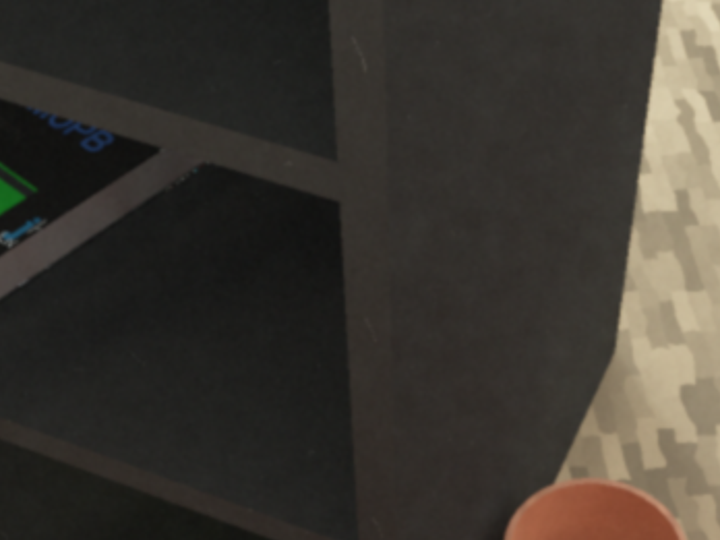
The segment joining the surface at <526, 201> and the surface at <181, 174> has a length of 19.2cm.
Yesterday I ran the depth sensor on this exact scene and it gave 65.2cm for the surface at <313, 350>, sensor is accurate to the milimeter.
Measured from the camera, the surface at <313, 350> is 65.2cm away.
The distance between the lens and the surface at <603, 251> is 78.6cm.
